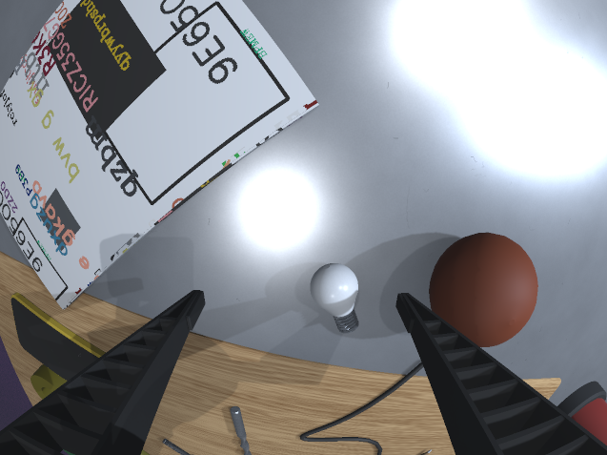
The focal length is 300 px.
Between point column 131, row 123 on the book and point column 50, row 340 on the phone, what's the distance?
about 20.5 cm
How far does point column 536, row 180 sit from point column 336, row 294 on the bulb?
about 13.3 cm
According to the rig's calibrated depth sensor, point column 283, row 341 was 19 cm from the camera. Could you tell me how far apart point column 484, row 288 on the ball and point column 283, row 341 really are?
about 12.8 cm
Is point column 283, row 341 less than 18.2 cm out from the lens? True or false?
false
